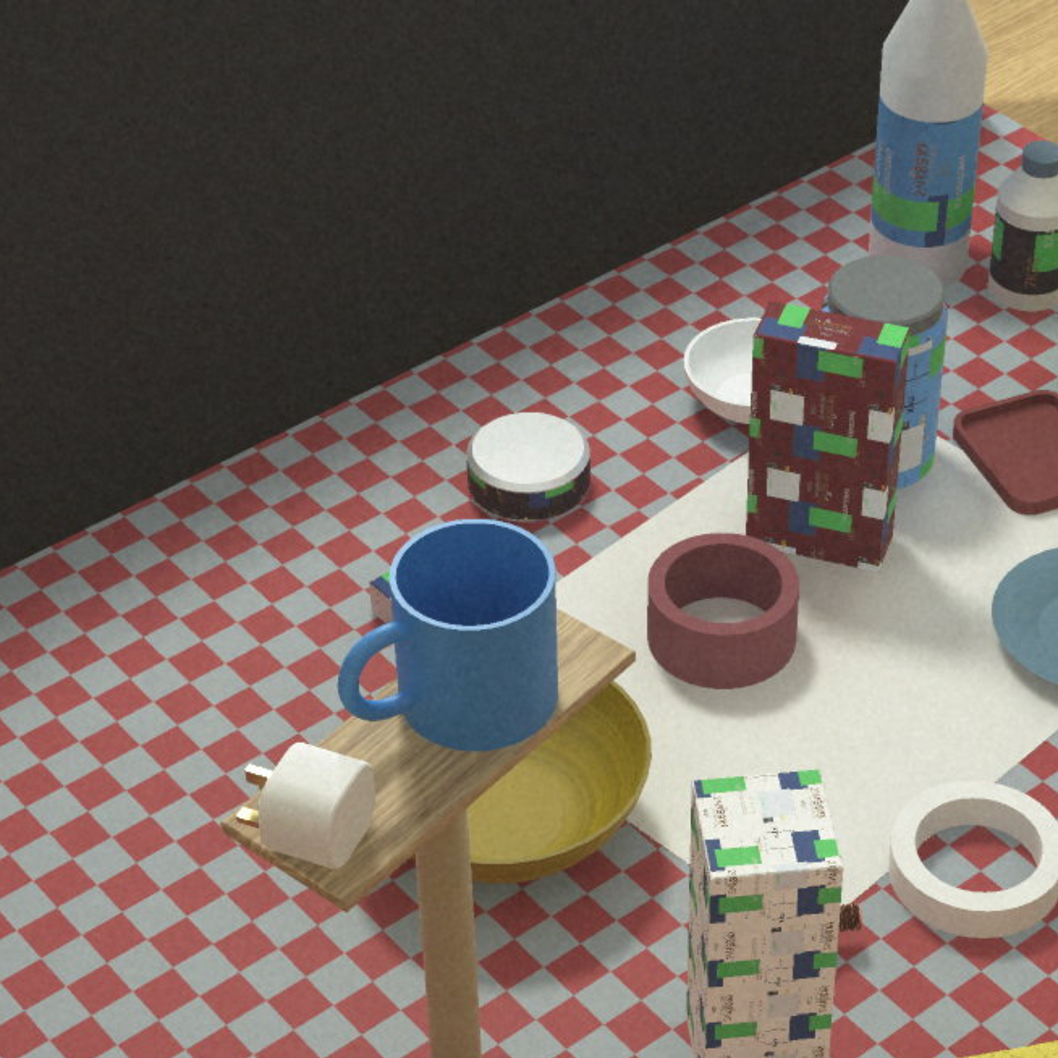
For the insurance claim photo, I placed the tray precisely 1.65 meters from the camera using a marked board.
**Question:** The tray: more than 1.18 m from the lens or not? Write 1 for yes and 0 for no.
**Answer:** 1

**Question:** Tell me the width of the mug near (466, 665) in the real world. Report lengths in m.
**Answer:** 0.07 m

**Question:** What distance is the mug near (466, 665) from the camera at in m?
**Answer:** That's 1.09 m.

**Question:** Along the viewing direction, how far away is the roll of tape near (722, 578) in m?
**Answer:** 1.55 m.

